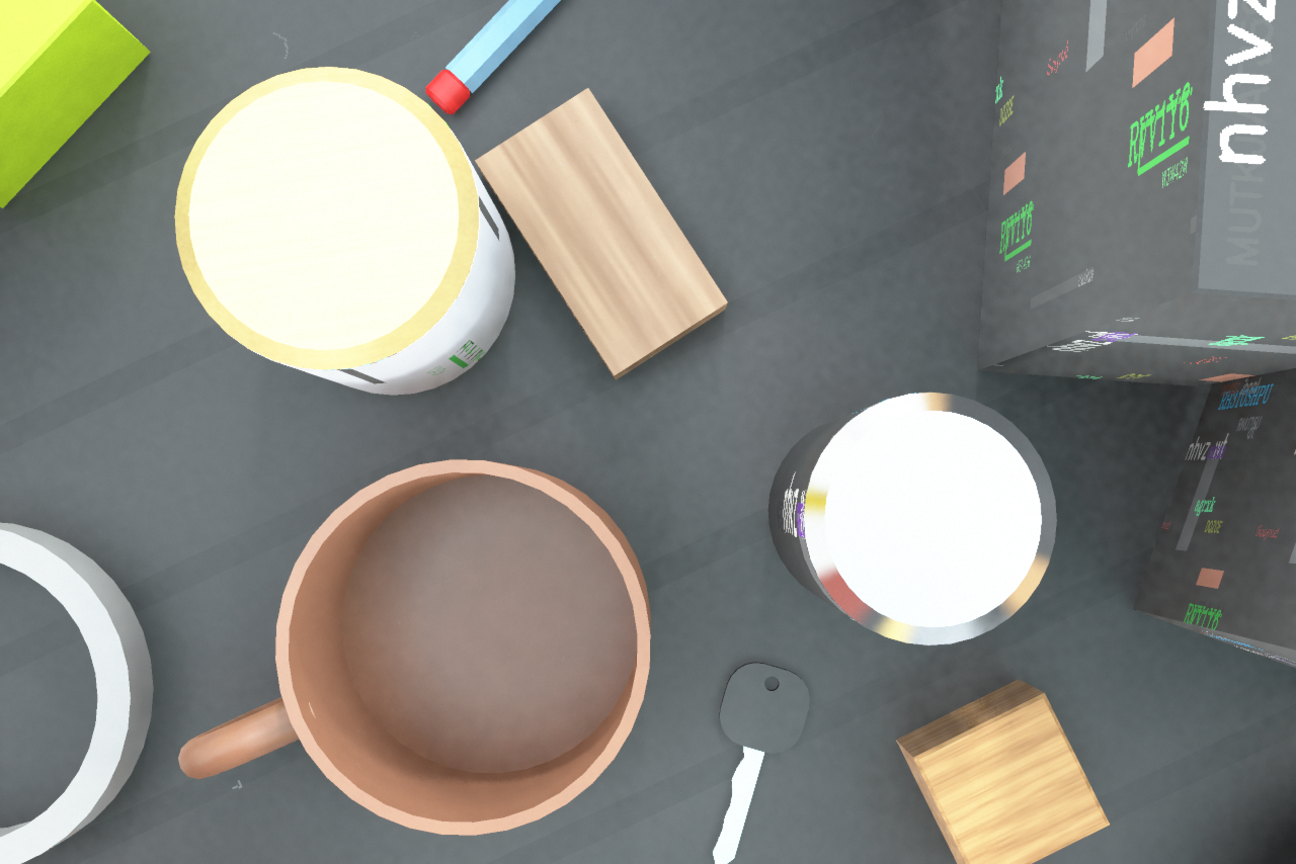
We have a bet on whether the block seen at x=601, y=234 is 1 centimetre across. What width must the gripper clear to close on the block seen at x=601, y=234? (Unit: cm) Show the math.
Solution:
Depth ≈ 52.5 cm
Opposite edges: (544, 270), (658, 197)
Size in the image = sqrt((658 - 544)^2 + (270 - 197)^2) = 135 px
Focal length ≈ 1980 px
Physical size = depth * size in the image / focal length = 52.5 * 135 / 1980 = 3.6 cm
